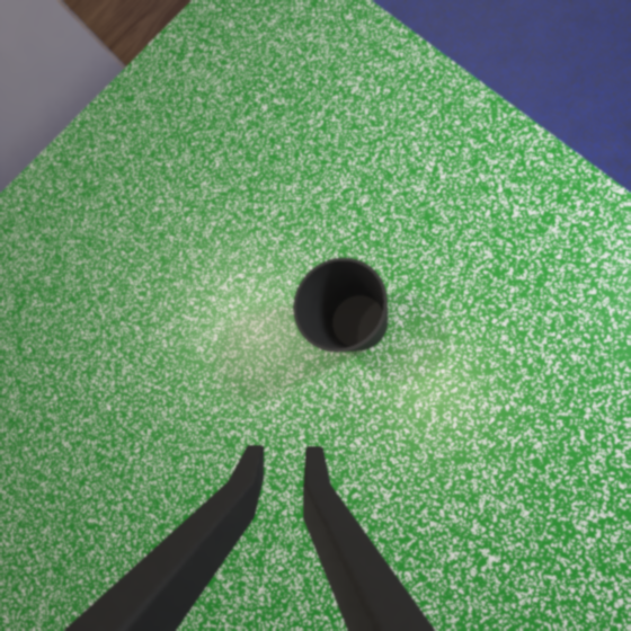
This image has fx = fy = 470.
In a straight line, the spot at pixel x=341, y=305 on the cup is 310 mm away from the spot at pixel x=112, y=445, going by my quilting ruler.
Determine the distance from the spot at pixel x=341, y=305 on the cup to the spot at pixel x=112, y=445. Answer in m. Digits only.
0.31
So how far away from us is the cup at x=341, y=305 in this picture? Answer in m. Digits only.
0.484
